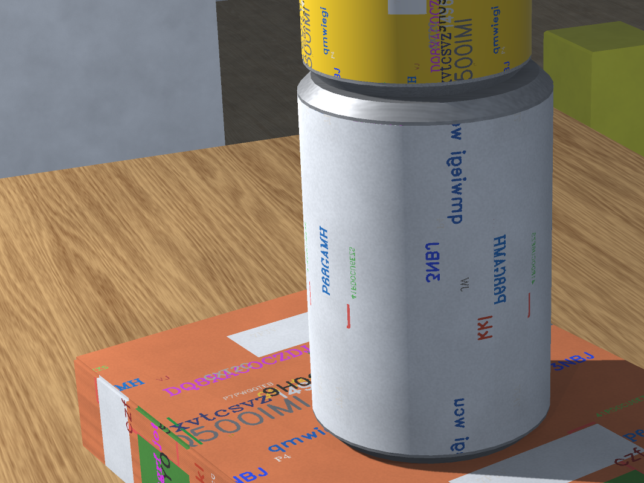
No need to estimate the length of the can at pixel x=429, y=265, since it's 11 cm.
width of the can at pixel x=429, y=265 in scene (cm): 7
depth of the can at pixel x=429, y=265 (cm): 46
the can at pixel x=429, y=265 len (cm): 11
